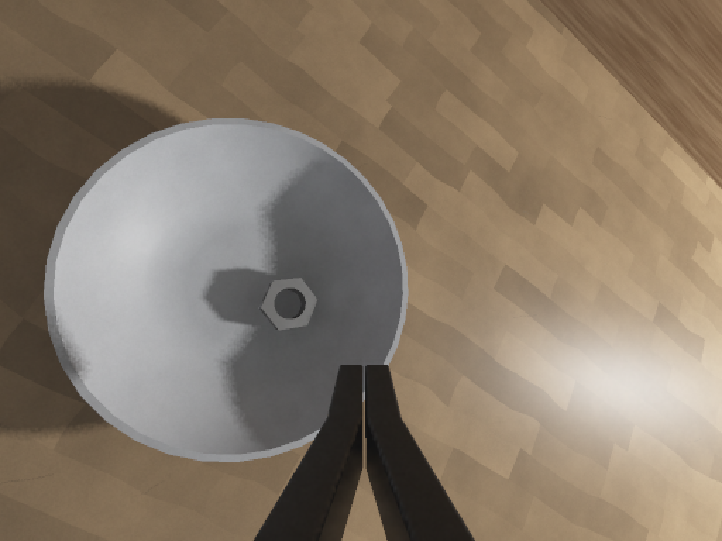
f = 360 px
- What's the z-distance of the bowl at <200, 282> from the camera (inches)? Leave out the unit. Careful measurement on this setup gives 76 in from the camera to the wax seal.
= 7.3
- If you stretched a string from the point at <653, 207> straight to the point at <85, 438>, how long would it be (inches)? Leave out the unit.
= 17.8
